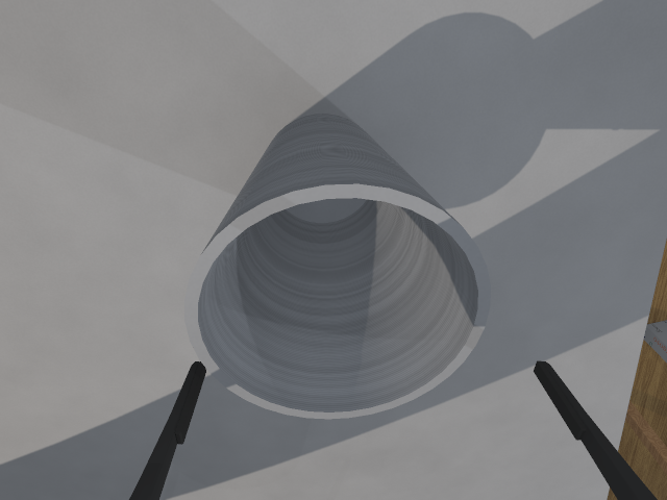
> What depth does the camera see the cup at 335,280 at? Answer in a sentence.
I'd estimate 159 millimetres.
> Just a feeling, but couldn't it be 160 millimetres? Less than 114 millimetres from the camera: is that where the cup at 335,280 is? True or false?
False.
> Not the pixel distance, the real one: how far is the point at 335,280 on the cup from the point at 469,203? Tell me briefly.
79 millimetres
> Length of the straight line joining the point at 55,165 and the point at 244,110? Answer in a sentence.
I get 81 millimetres.
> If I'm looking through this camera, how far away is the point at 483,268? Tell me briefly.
Estimated at 94 millimetres.
